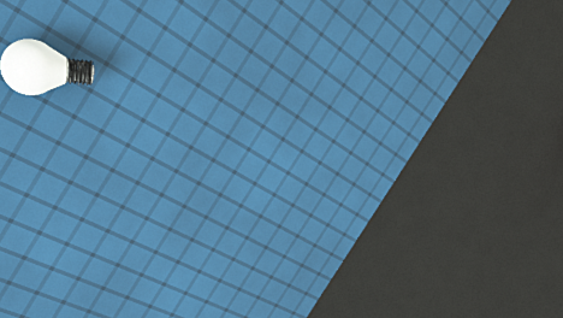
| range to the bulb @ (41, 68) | 12.3 inches. |
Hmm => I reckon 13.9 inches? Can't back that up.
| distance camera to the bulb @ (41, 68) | 12.3 inches. |
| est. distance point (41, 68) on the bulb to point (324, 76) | 7.1 inches. |
